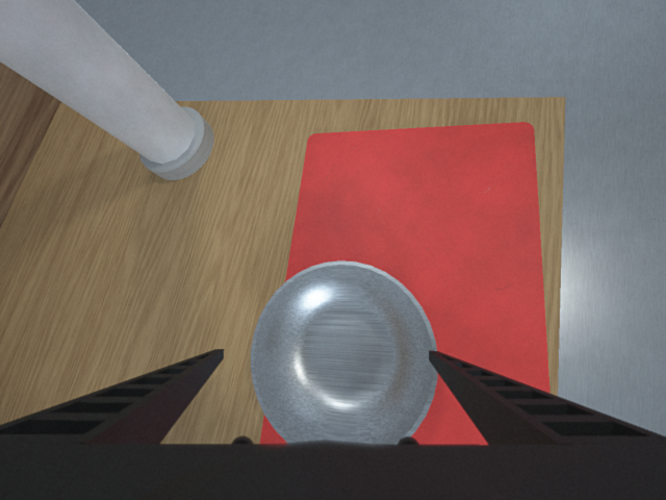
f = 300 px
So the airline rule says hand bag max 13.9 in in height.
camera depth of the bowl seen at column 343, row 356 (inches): 9.9
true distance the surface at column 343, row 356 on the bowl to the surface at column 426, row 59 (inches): 48
